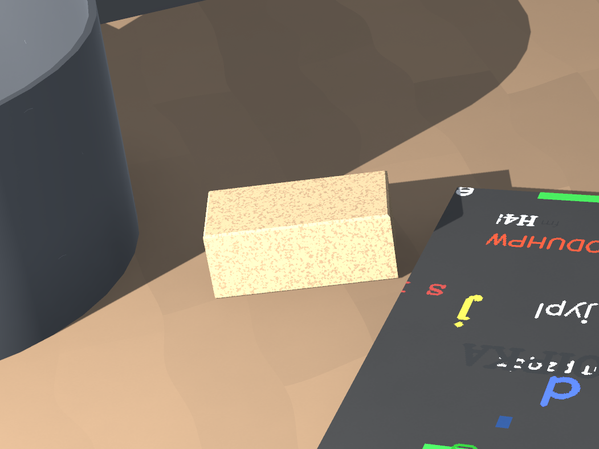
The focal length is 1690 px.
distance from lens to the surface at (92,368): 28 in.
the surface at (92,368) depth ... 28 in.
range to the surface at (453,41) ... 36.6 in.
